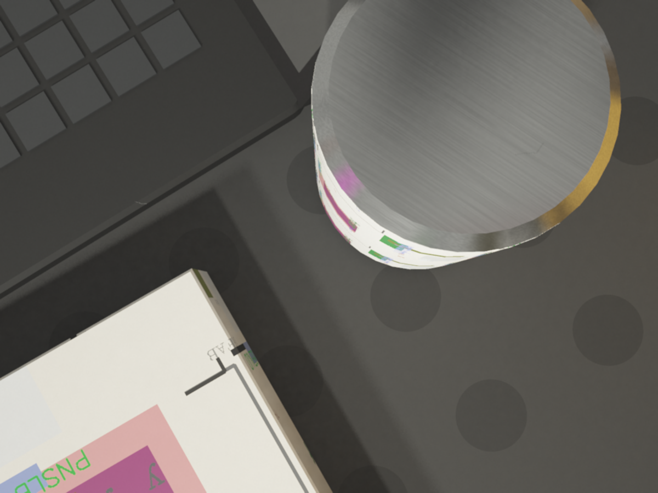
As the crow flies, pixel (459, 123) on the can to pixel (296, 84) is 10.9cm.
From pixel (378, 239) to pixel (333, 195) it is 1.8cm.
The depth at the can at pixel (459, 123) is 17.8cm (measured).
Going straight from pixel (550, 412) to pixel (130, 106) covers 19cm.
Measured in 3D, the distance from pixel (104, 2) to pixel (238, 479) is 17.5cm.
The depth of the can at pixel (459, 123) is 17.8cm.
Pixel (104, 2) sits 27.9cm from the camera.
